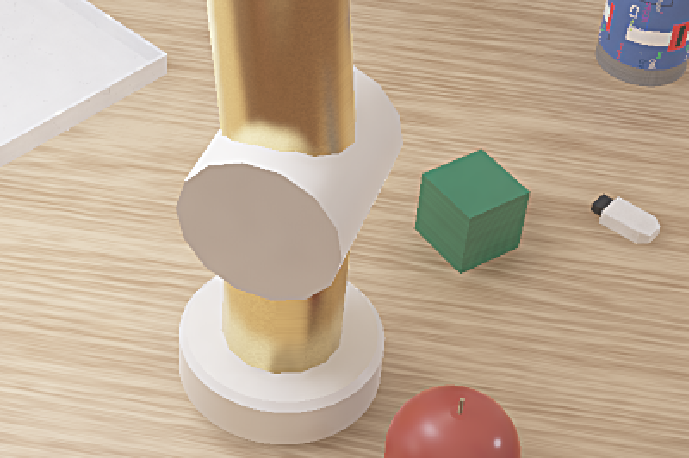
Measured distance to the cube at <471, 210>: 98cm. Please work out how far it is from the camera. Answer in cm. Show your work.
Depth = 98.0 cm (as stated)
Answer: 98.0 cm
